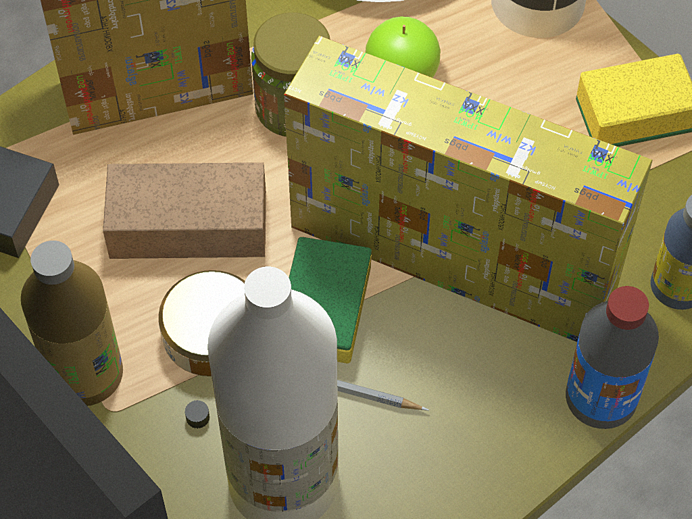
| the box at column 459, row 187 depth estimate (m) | 1.31 |
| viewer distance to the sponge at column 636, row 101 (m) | 1.5 |
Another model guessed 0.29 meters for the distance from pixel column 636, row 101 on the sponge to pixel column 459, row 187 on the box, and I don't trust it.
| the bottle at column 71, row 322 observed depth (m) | 1.28 |
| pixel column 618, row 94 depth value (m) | 1.51 |
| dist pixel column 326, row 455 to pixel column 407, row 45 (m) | 0.42 |
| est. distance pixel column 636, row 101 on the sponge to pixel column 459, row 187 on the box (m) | 0.27 |
